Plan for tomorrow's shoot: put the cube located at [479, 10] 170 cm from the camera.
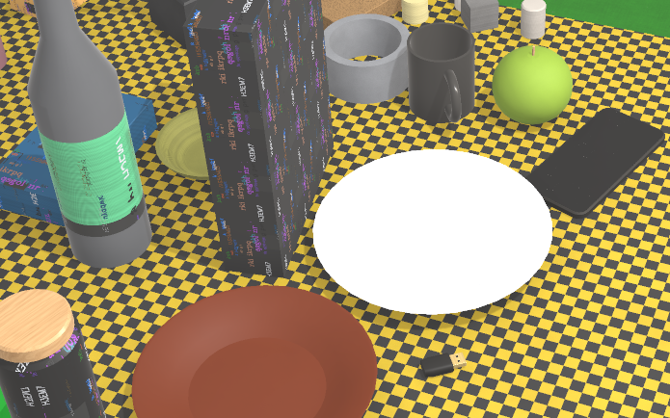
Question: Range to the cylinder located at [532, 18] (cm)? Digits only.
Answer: 143.5

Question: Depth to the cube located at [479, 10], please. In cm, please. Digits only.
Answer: 145.4

